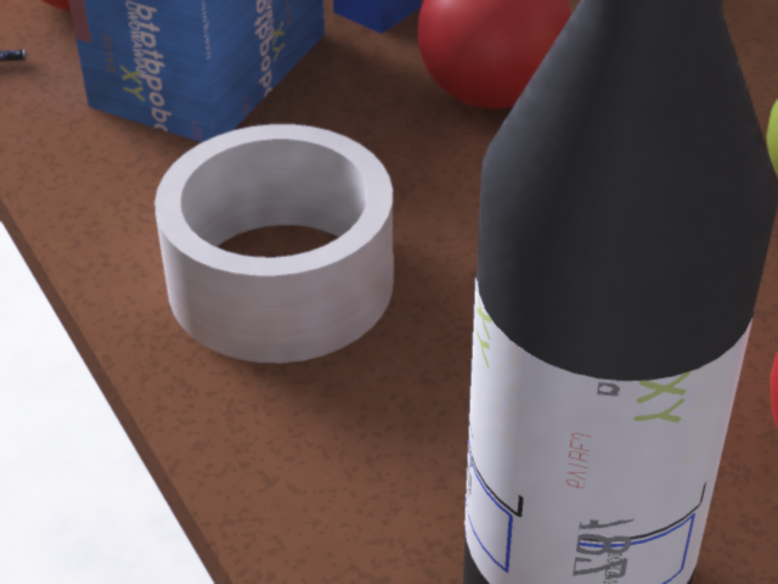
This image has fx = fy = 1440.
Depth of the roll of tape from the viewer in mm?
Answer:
~554 mm
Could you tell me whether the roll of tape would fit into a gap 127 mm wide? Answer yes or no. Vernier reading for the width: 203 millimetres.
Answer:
no
